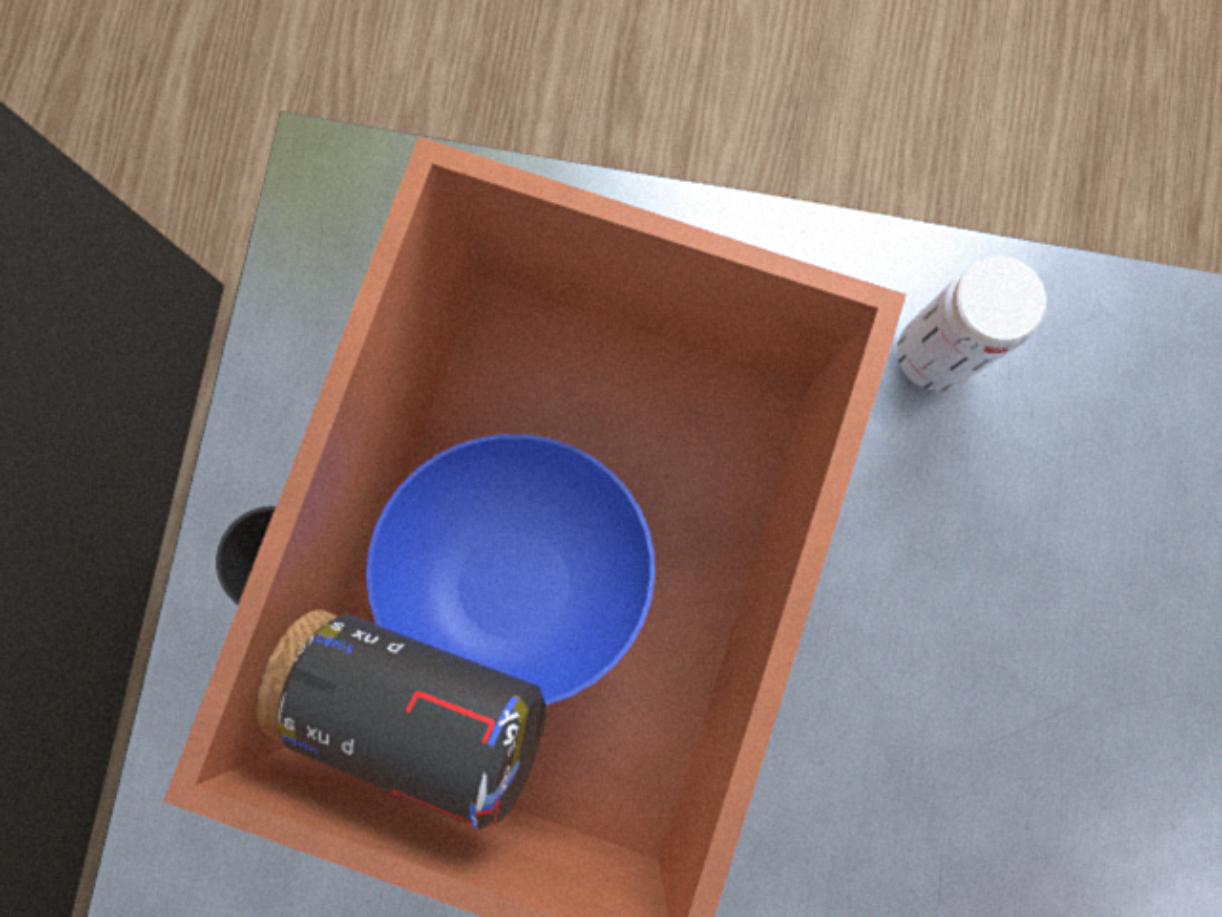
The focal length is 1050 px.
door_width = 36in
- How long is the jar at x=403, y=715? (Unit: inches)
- It's 6.4in long.
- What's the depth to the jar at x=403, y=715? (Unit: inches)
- About 22.4in.
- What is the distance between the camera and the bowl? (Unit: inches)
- Close to 28.9in.
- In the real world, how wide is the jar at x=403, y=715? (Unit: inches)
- About 3.2in across.
